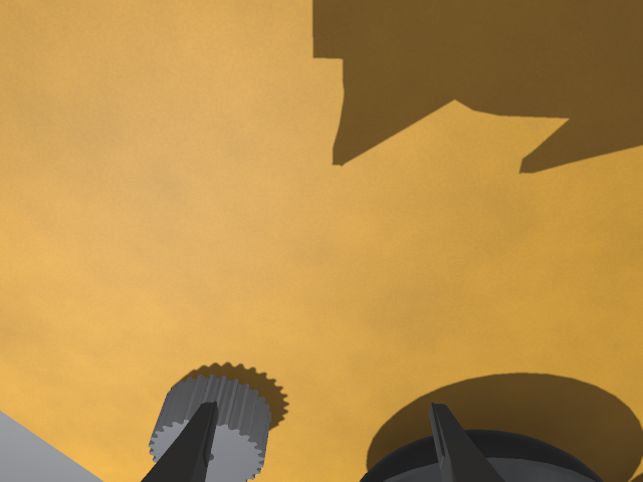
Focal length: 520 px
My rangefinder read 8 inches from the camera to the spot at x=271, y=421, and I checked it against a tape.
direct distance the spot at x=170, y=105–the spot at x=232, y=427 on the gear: 4 inches
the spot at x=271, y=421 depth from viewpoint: 8 inches
